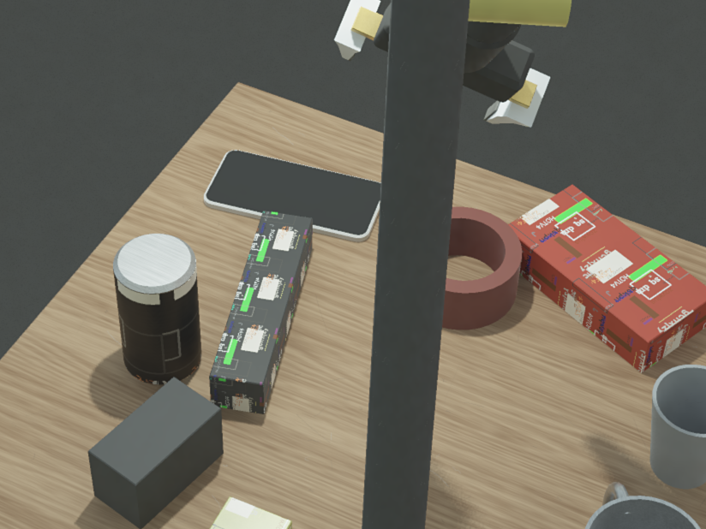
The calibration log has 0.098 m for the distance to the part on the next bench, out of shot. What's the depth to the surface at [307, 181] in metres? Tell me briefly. The depth of the surface at [307, 181] is 1.56 metres.
